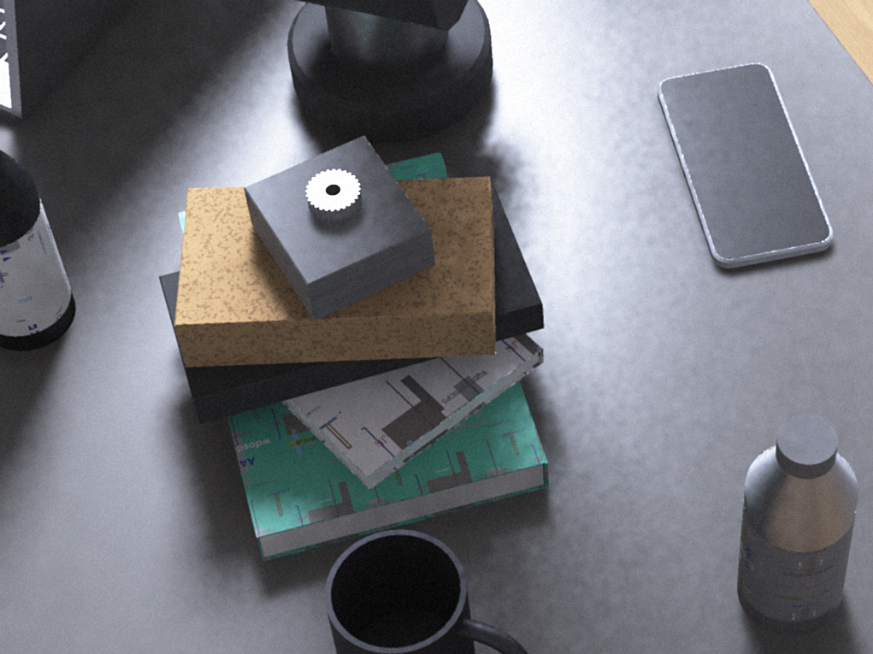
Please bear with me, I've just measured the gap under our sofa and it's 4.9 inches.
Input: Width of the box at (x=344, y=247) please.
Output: 3.1 inches.
